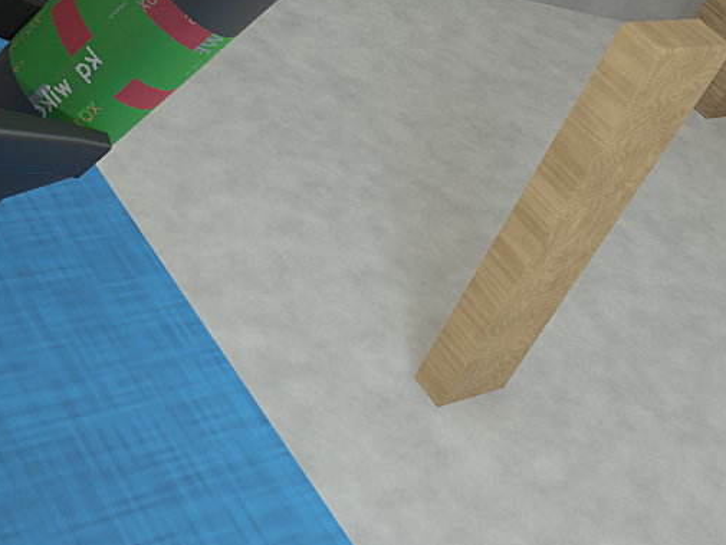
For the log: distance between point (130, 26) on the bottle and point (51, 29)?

3.7 cm

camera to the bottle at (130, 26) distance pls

41.9 cm

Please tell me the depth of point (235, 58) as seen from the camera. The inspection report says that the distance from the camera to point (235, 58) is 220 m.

That 220 m doesn't fit this picture. I'd estimate 218.5 cm.

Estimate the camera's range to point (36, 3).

46.2 cm

